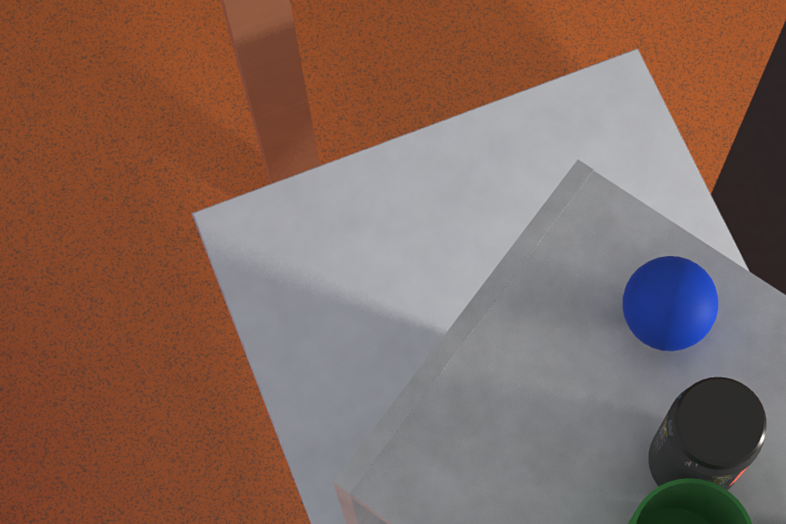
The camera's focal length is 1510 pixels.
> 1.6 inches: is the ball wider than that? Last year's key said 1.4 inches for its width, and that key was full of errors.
Yes
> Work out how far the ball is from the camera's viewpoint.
The ball sits about 40.8 inches away.
